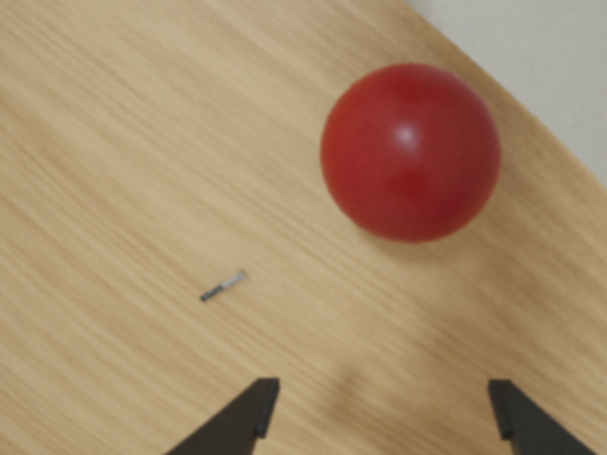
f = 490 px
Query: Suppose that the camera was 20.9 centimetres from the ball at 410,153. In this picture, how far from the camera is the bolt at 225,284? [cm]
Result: Depth: 34 centimetres.
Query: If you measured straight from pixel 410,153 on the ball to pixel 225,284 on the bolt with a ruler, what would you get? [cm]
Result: Straight line: 18.2 centimetres.
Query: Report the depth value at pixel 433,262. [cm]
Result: Depth: 32.4 centimetres.
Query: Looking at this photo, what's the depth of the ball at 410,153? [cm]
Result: You said it's 20.9 centimetres.
